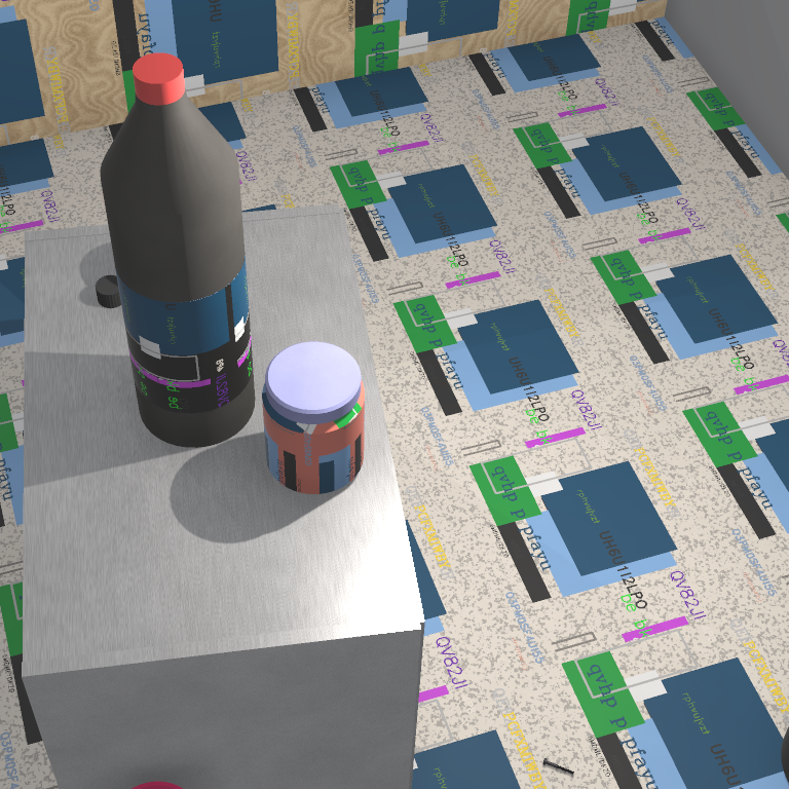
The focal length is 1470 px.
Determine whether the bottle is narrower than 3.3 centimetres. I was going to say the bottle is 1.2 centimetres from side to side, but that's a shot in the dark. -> No.
